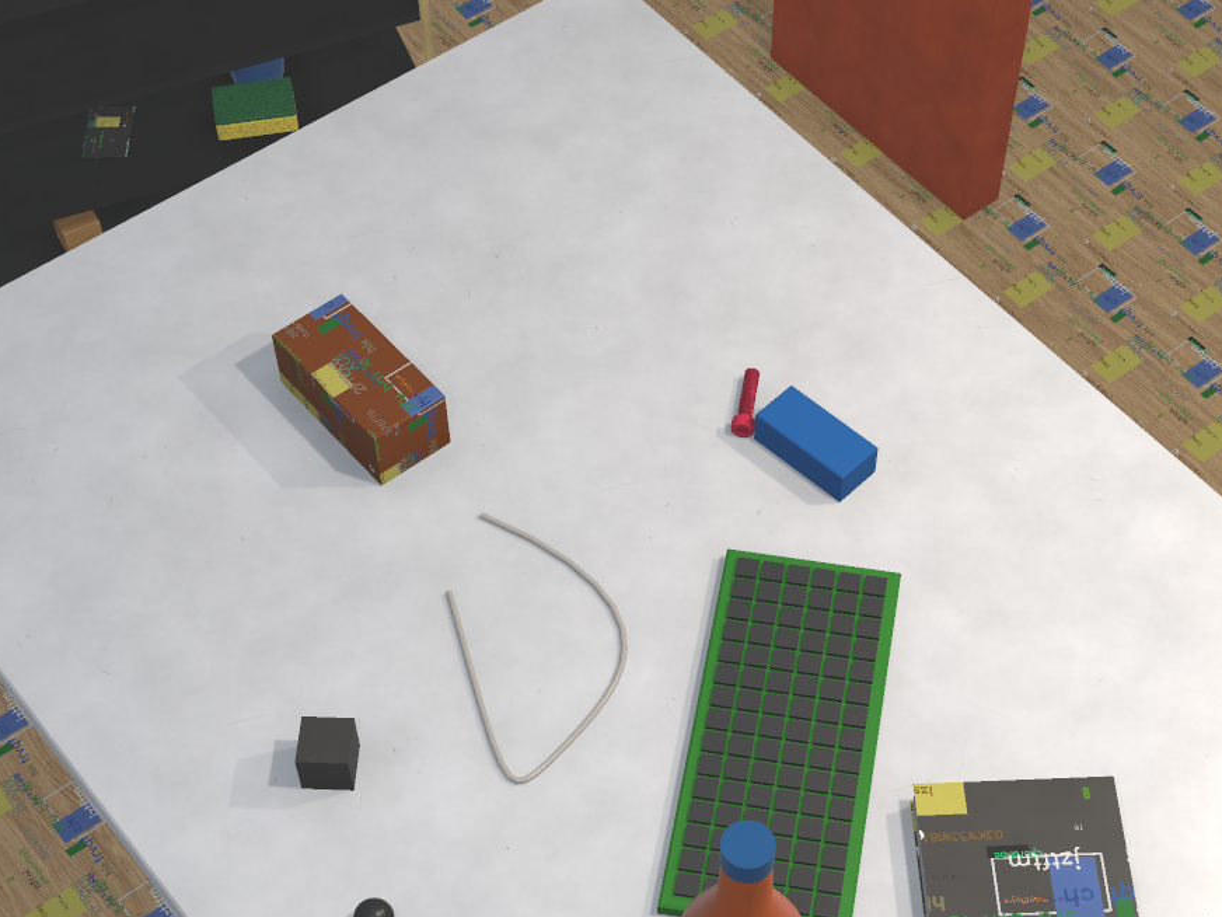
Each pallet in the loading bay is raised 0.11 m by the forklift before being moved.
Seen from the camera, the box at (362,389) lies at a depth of 1.73 m.
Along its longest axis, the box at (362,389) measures 0.15 m.
